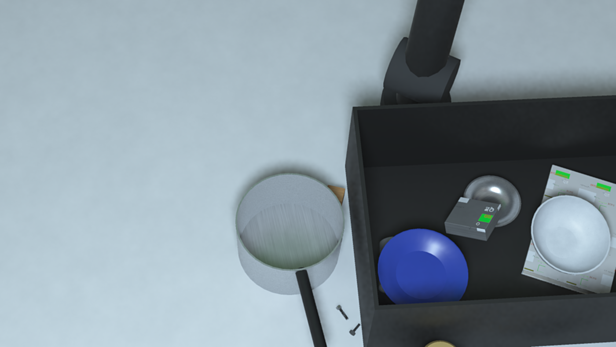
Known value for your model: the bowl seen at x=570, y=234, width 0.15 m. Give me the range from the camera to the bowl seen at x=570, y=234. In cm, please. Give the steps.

Real span = 15.0 cm (from the question)
Edge pixels: (531, 234), (610, 234)
Apparent span = 610 − 531 = 79 px
Focal length ≈ 1210 px
Depth = focal length × real span / apparent span = 1210 × 15.0 / 79 = 229.7 cm
